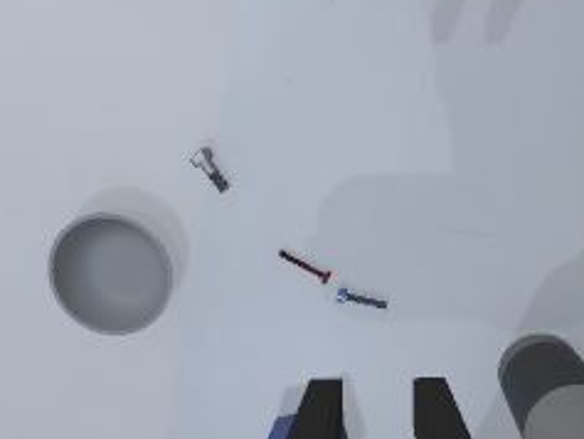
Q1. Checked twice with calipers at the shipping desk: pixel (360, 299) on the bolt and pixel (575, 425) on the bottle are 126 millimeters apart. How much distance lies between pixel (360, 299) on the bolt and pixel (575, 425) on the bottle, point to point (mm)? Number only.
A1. 126

